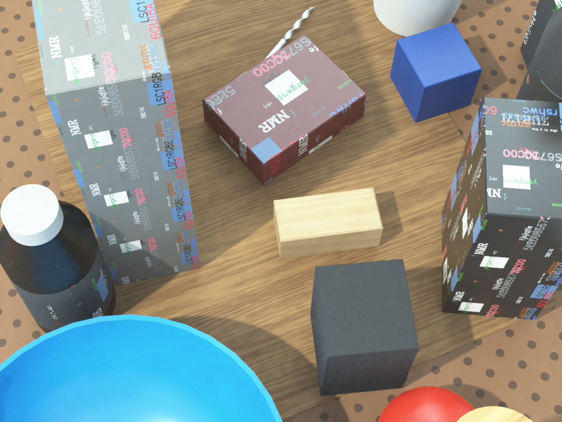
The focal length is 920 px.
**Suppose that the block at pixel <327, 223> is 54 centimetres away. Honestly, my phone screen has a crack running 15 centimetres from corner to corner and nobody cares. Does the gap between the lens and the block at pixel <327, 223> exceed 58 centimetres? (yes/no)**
No.

